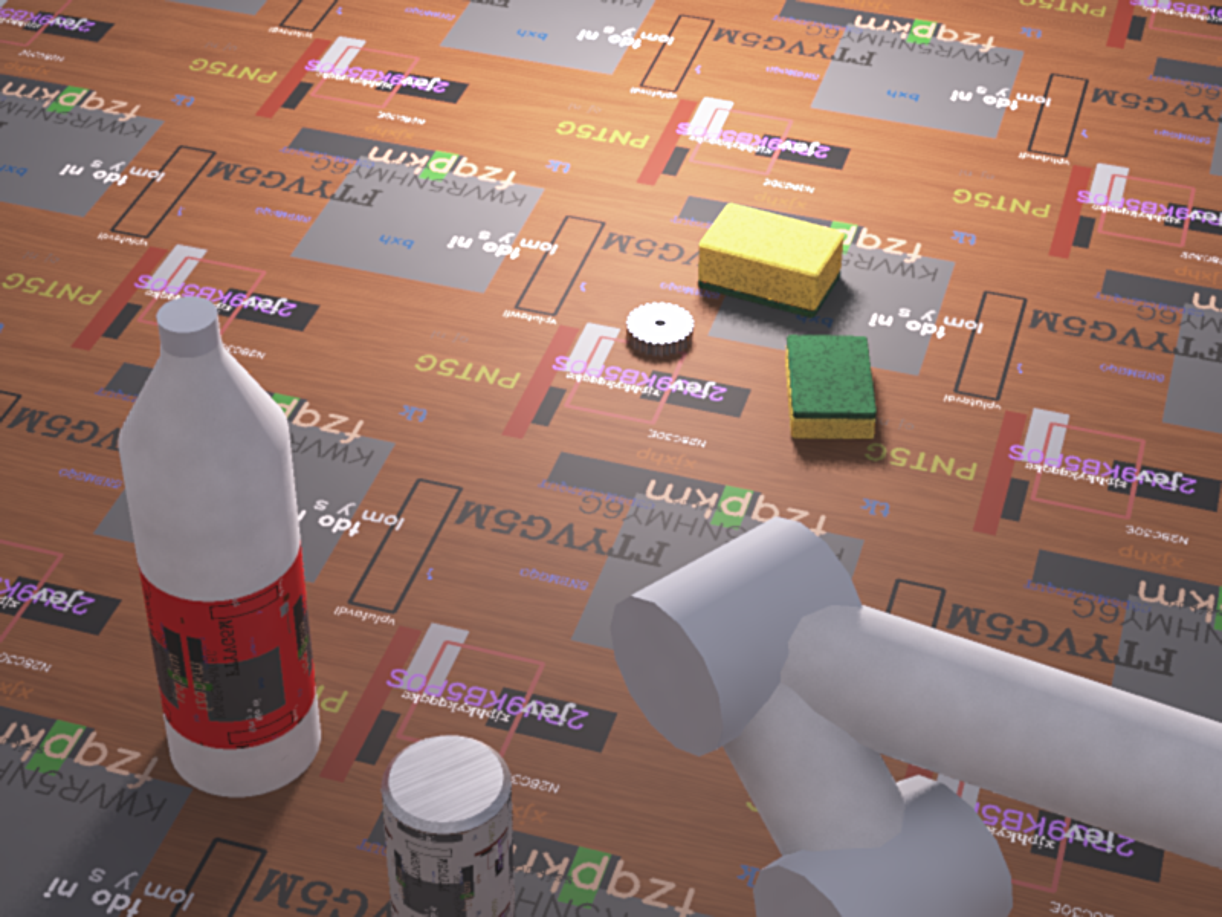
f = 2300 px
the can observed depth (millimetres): 1146
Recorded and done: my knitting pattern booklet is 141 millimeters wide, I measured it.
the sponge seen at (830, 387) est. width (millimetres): 58
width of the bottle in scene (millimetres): 85
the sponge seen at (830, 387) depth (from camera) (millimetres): 1570
